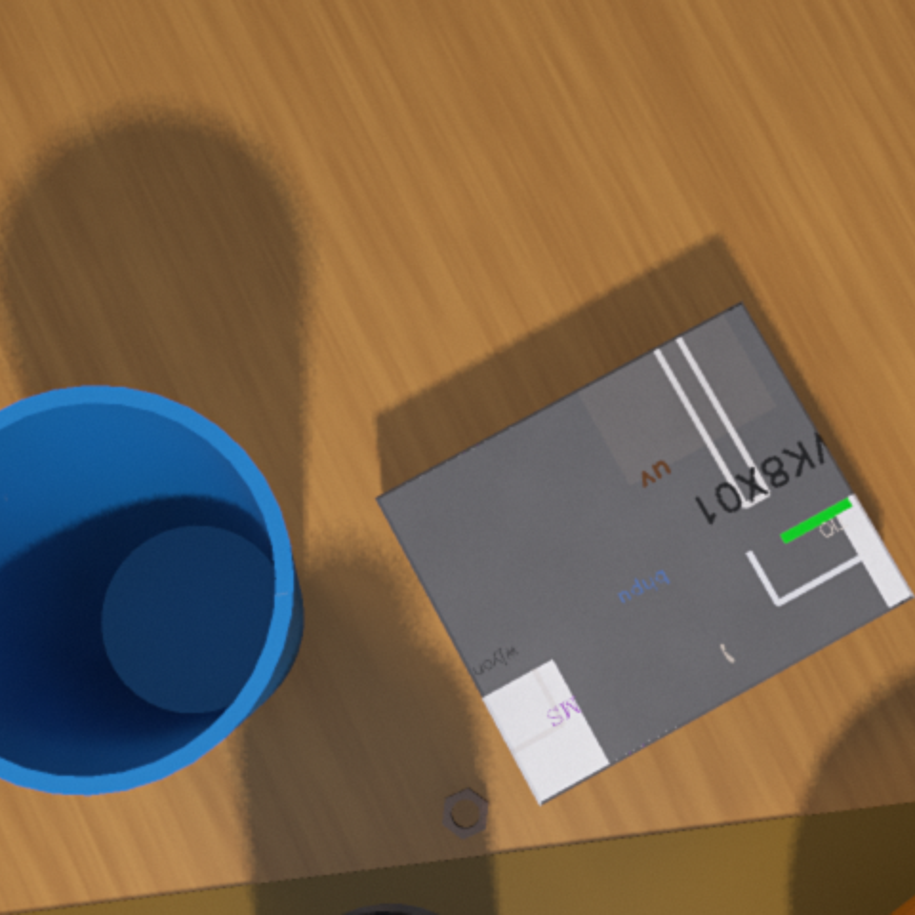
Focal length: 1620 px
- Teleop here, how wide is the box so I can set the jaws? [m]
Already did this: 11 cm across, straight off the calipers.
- 0.11 m.
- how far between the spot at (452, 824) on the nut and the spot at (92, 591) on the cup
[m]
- About 0.116 m.
